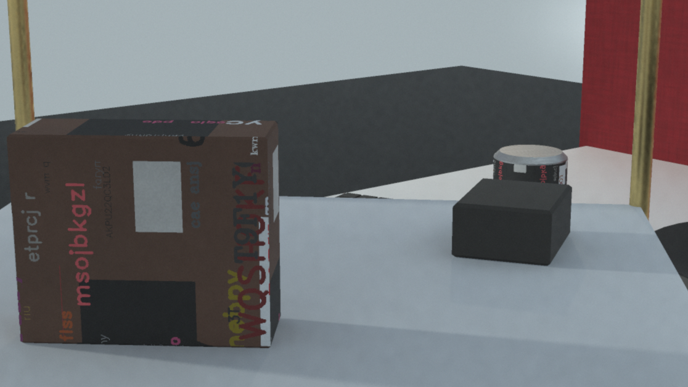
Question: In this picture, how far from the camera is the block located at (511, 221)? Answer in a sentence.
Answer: It's 47.5 centimetres away.

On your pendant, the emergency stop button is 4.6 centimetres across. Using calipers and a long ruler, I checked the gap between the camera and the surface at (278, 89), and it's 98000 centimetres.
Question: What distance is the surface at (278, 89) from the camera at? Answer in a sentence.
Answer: That 98000 centimetres doesn't fit this picture. I'd estimate 640.2 centimetres.

